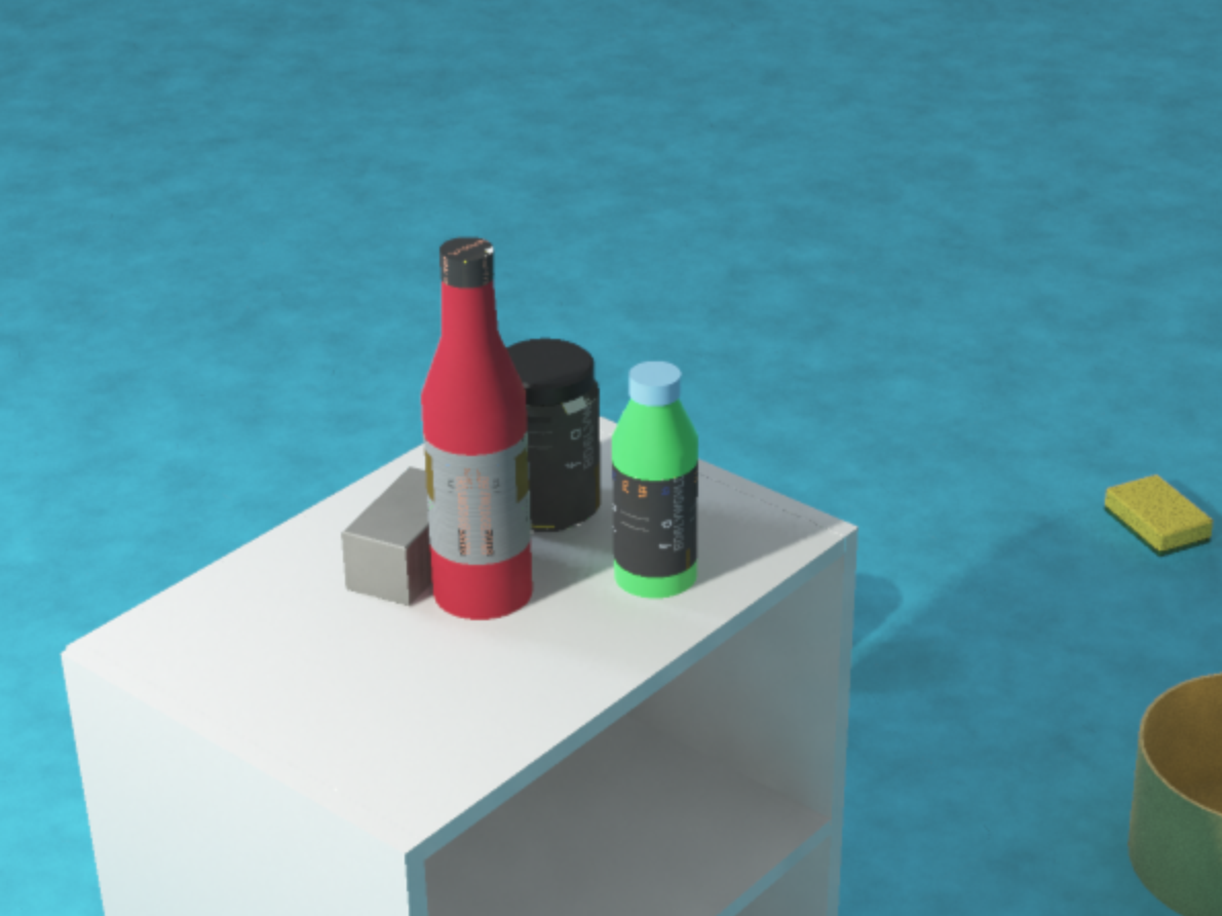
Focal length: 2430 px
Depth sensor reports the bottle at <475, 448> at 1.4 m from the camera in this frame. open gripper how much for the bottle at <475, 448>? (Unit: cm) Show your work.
Depth = 140.0 cm, as given
Endpoints: (423, 431), (527, 425)
Size in pixels = √((527 − 423)² + (431 − 425)²) = 104 px
True size = depth × size in pixels / focal length = 140.0 × 104 / 2430 = 6.0 cm
